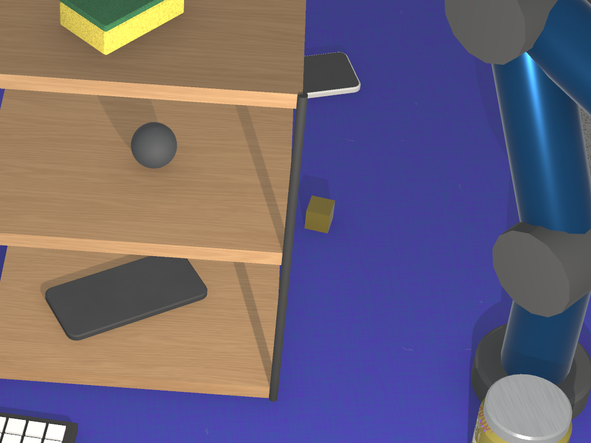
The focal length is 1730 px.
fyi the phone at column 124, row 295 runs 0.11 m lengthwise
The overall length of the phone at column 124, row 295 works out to 0.11 m.
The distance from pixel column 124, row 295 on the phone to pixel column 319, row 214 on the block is 0.17 m.
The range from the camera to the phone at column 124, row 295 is 1.25 m.
